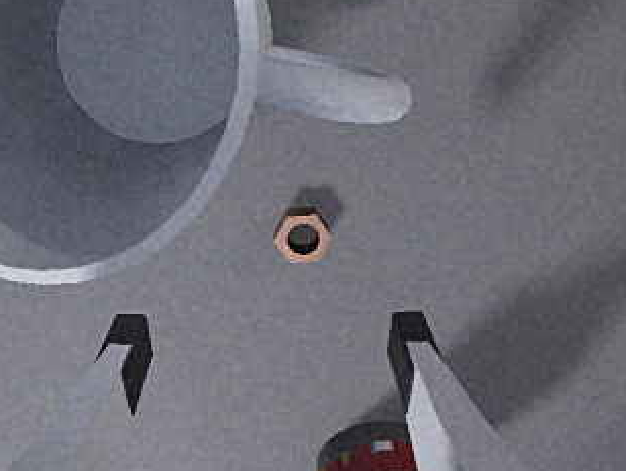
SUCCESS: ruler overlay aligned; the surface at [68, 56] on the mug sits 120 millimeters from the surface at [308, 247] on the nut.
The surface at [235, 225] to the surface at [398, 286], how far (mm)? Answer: about 74 millimeters
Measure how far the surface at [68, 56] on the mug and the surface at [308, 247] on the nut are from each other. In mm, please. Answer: 120 millimeters
